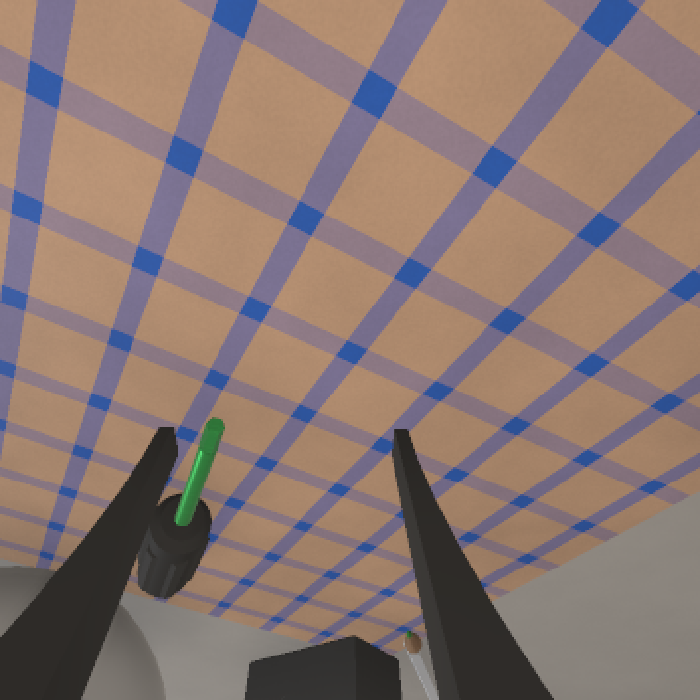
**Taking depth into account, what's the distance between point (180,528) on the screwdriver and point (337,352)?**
Roughly 88 mm

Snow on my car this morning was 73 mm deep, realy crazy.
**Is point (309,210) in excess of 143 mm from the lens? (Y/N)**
N

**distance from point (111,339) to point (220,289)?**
Roughly 38 mm

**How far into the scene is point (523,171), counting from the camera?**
Roughly 86 mm

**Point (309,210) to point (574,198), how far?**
Roughly 57 mm

